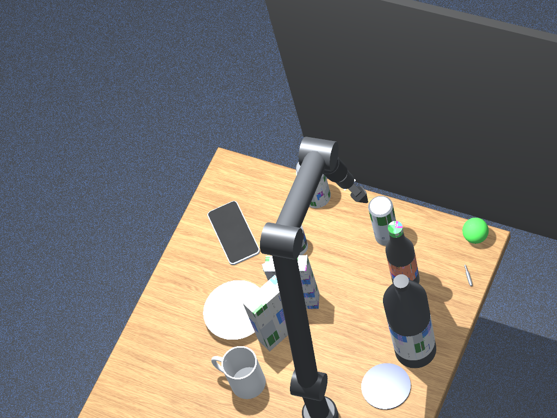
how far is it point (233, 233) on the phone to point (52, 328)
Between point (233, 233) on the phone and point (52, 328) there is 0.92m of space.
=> 0.92m.
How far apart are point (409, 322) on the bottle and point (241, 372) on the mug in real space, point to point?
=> 0.43m.
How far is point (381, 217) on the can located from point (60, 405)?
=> 1.22m.
